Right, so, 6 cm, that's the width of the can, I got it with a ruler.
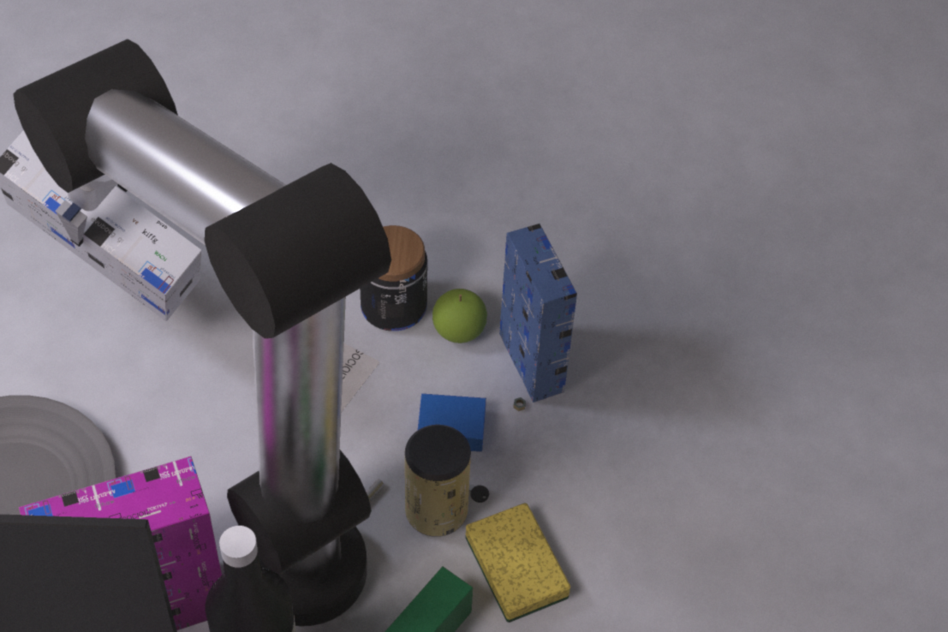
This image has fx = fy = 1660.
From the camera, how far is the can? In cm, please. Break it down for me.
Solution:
True span ≈ 6.0 cm, as given
Opposite edges: (405, 480), (468, 480)
Span in pixels = 468 − 405 = 63 px
Distance from the camera = focal length × true span ÷ span in pixels = 1660 × 6.0 ÷ 63 = 158.1 cm
